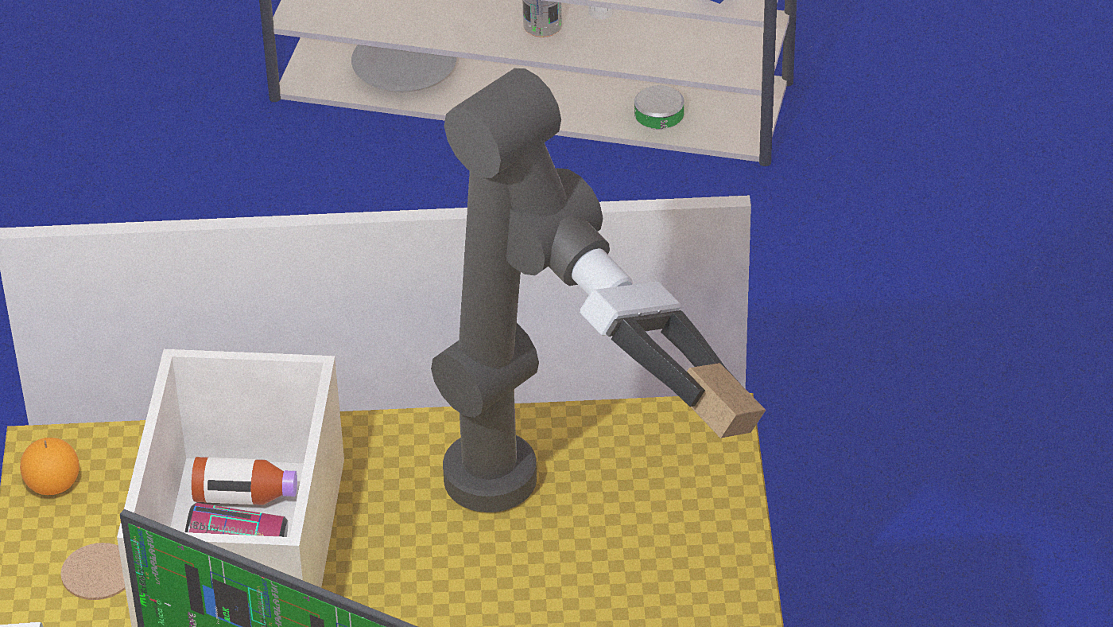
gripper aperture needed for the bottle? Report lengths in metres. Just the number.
0.05
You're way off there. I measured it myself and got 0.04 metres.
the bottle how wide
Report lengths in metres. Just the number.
0.04
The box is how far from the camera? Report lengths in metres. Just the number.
2.51
